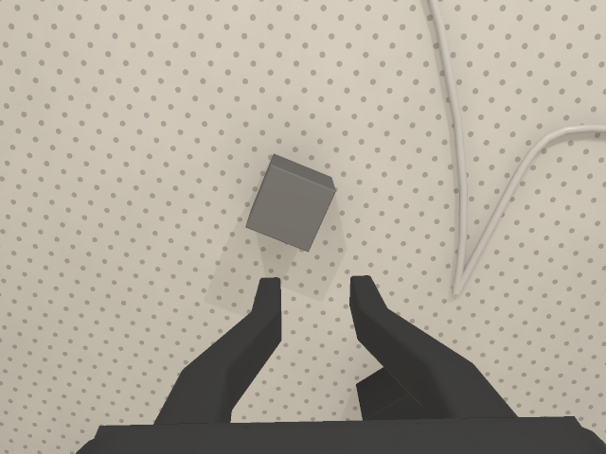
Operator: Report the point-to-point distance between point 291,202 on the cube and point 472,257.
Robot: About 11cm.
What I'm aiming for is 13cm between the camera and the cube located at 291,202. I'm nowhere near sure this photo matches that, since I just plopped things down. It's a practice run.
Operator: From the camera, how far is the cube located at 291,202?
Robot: About 25cm.
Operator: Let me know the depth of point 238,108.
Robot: About 27cm.
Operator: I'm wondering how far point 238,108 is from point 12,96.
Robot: About 12cm.
